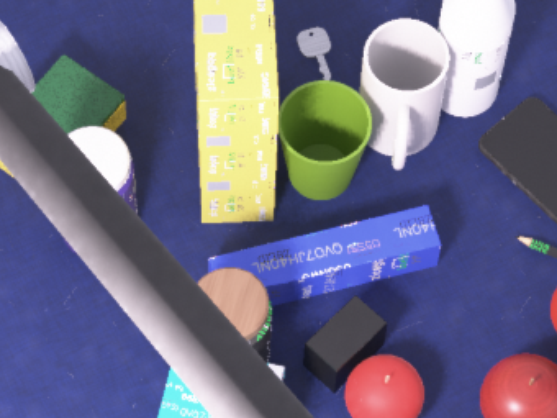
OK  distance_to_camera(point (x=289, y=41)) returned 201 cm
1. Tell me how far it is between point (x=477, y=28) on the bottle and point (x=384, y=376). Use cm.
Approx. 28 cm
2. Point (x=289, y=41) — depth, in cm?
201 cm
